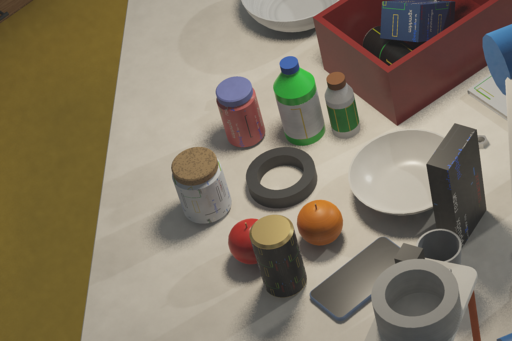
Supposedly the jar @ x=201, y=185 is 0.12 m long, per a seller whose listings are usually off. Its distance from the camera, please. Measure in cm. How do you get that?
Physical span ≈ 12.3 cm
Edge pixels: (188, 148), (213, 222)
Span in the image = √((213 − 188)² + (222 − 148)²) = 78 px
Focal length ≈ 1450 px
Distance = focal length × physical span / span in the image = 1450 × 12.3 / 78 = 228.7 cm
